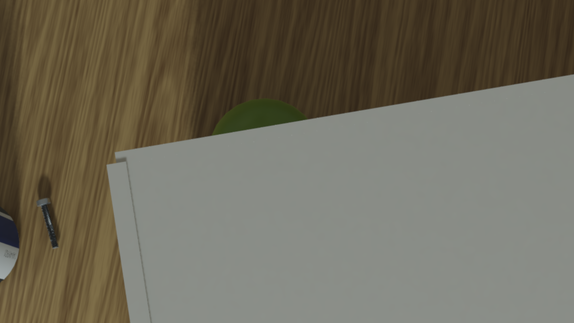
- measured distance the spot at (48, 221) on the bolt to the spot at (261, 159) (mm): 322
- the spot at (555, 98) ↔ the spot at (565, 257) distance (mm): 49
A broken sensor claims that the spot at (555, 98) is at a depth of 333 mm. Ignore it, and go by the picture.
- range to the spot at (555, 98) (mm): 361
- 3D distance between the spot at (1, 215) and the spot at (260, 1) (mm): 192
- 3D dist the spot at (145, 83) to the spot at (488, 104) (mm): 342
